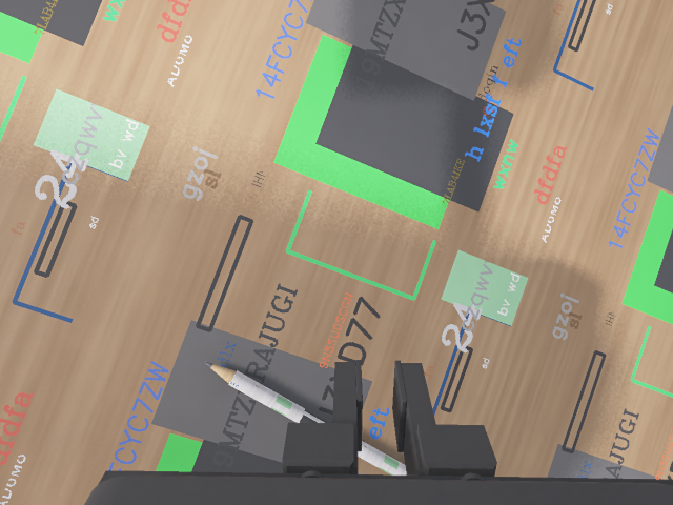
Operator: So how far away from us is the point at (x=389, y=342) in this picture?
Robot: ~9.4 inches
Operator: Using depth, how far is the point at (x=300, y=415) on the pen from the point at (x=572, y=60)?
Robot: ~9.2 inches
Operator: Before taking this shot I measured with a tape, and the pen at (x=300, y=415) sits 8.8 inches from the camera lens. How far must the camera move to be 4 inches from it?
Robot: 4.8 inches
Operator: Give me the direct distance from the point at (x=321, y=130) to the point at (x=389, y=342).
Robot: ~4.4 inches
